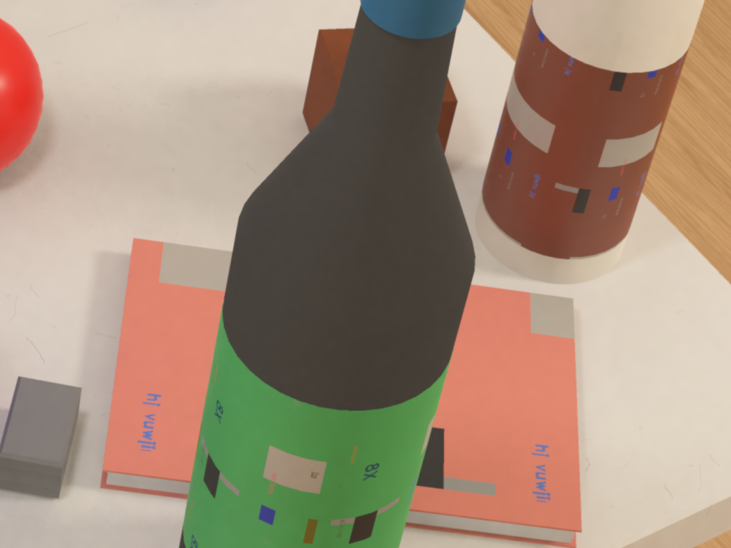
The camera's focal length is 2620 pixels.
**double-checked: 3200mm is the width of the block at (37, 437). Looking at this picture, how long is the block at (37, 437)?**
Approx. 43mm.

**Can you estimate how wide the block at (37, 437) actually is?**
3200mm can't be right. It looks like about 25mm.

